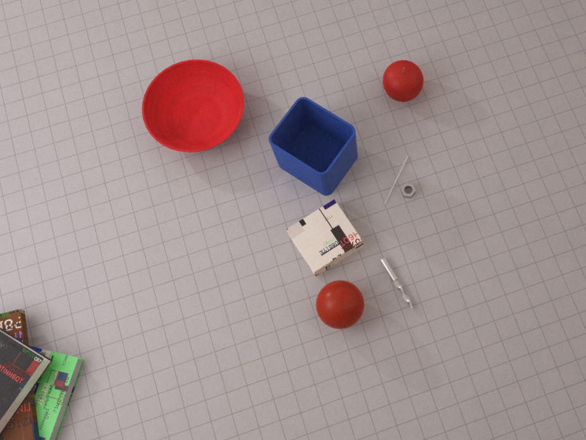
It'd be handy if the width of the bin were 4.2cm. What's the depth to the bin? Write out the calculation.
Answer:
Physical size ≈ 12.0 cm
Opposite edges: (279, 122), (350, 168)
Size in the image = √((350 − 279)² + (168 − 122)²) = 85 px
Focal length ≈ 690 px
Distance = focal length × physical size / size in the image = 690 × 12.0 / 85 = 97.4 cm
